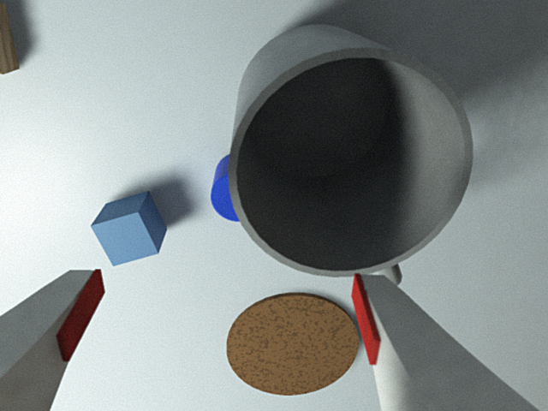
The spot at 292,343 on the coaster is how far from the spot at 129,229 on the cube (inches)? 5.9 inches
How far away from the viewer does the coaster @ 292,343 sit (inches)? 12.6 inches
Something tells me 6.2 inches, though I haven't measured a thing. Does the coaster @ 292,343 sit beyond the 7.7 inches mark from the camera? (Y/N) Y
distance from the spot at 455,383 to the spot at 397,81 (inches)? 6.1 inches
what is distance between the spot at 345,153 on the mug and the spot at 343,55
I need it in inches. 4.8 inches
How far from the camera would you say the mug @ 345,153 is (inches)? 10 inches
